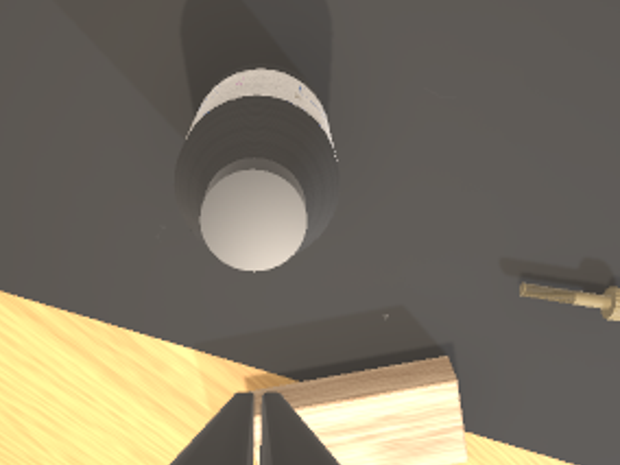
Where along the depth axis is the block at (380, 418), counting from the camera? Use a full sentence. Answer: The block at (380, 418) is at a depth of 363 mm.
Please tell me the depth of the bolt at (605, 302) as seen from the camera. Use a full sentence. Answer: In camera coordinates, the bolt at (605, 302) has a depth of 364 mm.
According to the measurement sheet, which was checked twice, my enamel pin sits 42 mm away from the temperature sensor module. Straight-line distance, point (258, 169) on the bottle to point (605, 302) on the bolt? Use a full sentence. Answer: In the real scene, point (258, 169) on the bottle and point (605, 302) on the bolt are separated by 201 mm, point to point.
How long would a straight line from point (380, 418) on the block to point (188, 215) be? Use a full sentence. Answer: Going straight from point (380, 418) on the block to point (188, 215) covers 150 mm.
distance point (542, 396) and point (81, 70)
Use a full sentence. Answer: A string stretched from point (542, 396) to point (81, 70) would measure 251 mm.
